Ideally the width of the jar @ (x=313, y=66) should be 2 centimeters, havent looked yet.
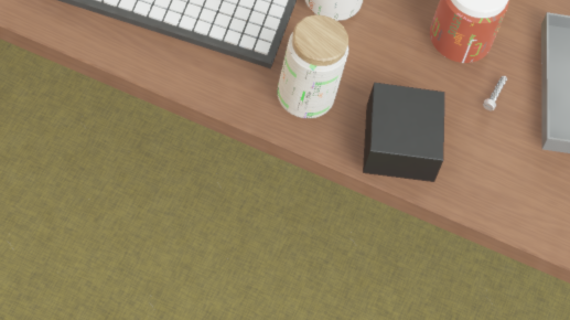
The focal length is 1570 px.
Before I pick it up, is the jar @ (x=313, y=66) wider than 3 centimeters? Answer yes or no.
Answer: yes
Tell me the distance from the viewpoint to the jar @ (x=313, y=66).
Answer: The depth of the jar @ (x=313, y=66) is 178 centimeters.
